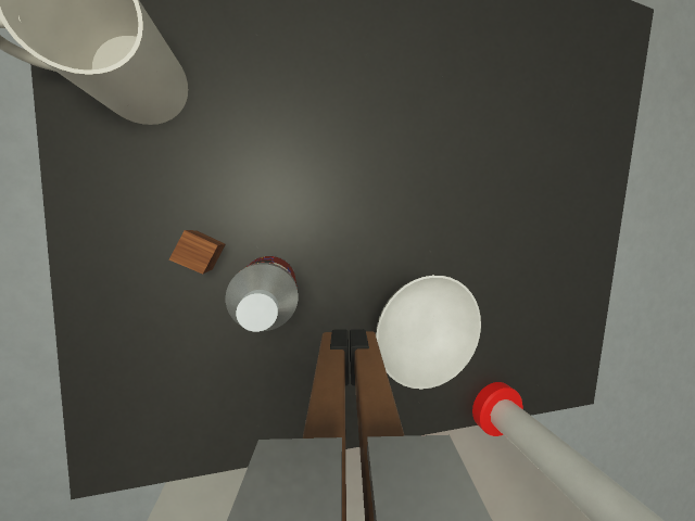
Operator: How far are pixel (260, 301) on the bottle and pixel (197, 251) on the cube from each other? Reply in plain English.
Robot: The Euclidean distance from pixel (260, 301) on the bottle to pixel (197, 251) on the cube measures 13.1 centimeters.
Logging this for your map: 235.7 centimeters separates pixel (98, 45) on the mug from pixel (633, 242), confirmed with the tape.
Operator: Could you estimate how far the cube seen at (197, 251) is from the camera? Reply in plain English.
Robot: The cube seen at (197, 251) sits 26.1 centimeters from the camera.
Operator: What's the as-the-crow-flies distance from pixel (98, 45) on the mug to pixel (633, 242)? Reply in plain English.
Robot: From pixel (98, 45) on the mug to pixel (633, 242) it is 235.7 centimeters.
